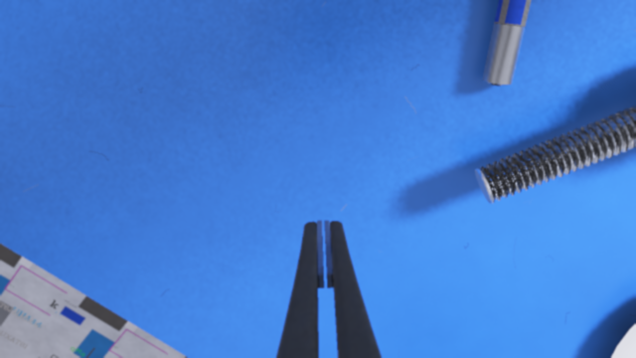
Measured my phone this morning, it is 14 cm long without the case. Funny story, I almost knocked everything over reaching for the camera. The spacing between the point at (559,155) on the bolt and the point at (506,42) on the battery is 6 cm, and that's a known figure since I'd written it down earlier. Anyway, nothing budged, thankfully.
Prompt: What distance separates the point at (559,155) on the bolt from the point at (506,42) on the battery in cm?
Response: 6 cm.

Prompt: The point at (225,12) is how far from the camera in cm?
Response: 24.6 cm.

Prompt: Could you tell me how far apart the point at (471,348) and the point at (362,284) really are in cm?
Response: 8.5 cm.

